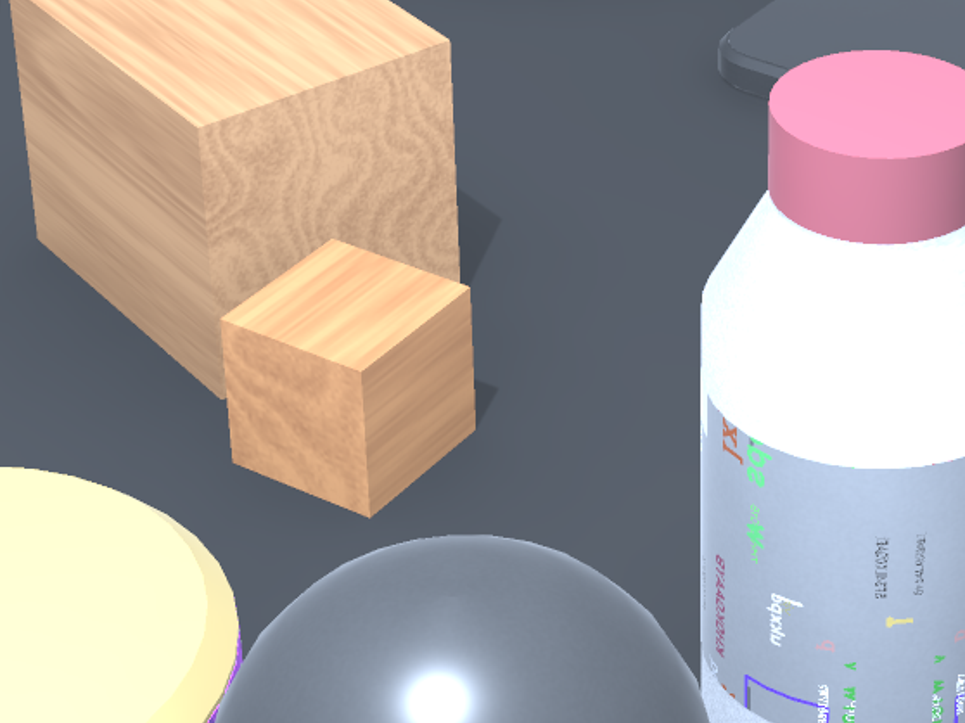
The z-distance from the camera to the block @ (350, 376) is 19.4 inches.
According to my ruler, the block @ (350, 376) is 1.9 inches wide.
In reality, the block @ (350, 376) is 1.9 inches wide.
